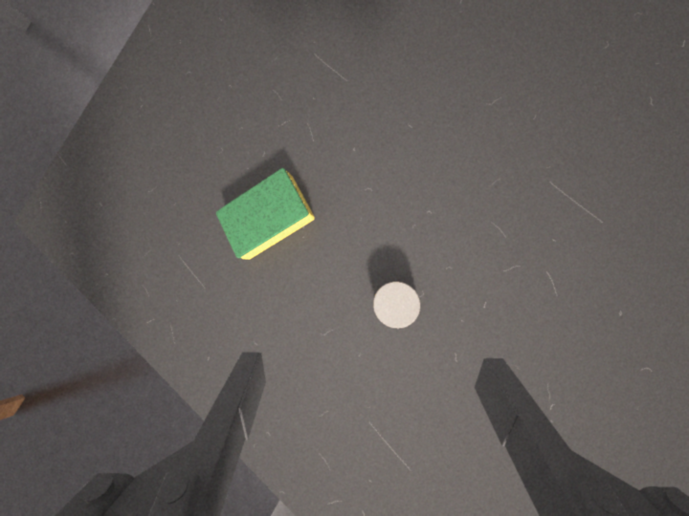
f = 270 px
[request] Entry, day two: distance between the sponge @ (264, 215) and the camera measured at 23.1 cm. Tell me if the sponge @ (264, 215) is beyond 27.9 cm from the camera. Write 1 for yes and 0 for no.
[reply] 0
